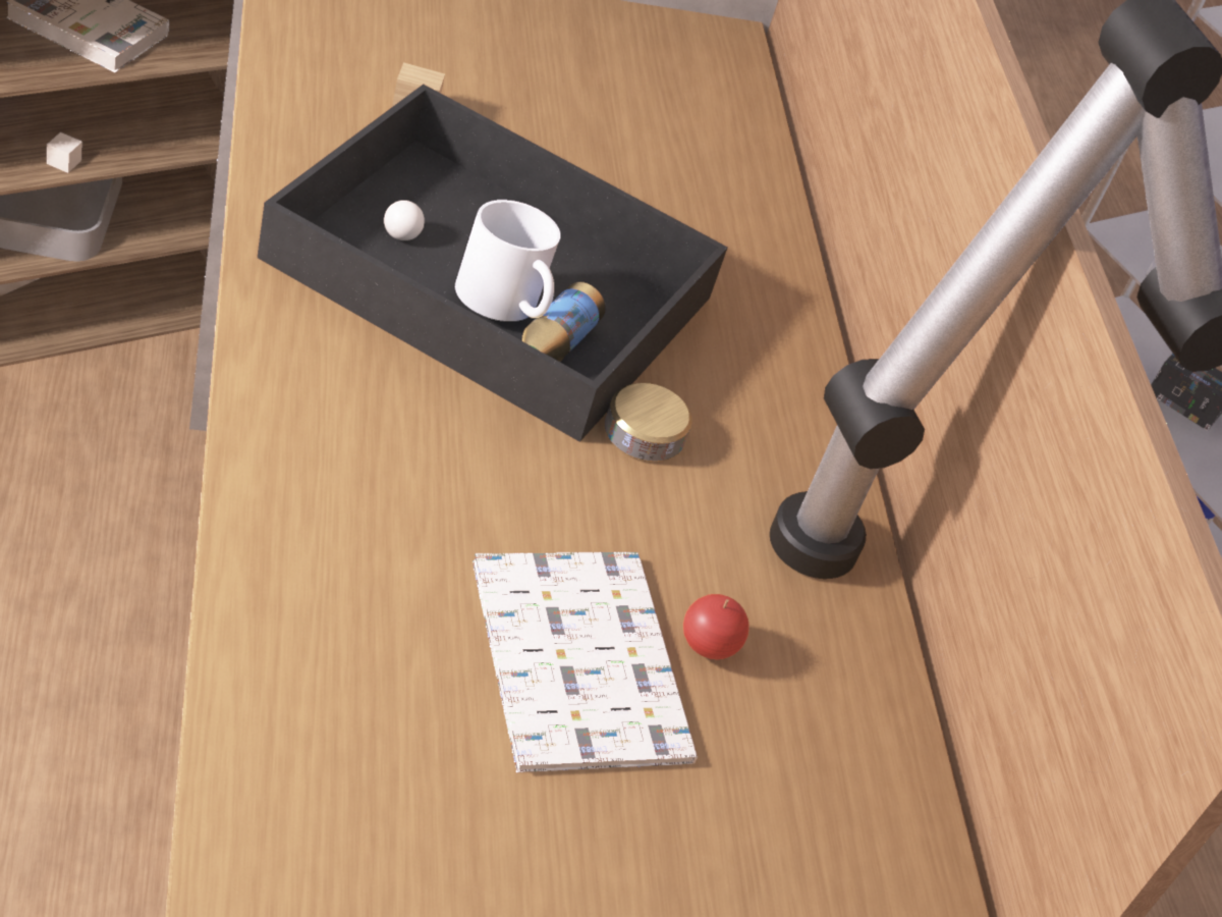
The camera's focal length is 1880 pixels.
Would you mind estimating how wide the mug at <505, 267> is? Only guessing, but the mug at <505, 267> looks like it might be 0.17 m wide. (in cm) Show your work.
Distance from the camera: about 192.5 cm
Edges: (466, 248), (551, 274)
Span in the image = sqrt((551 - 466)^2 + (274 - 248)^2) = 89 px
Actual span = distance from the camera * span in the image / focal length = 192.5 * 89 / 1880 = 9.1 cm
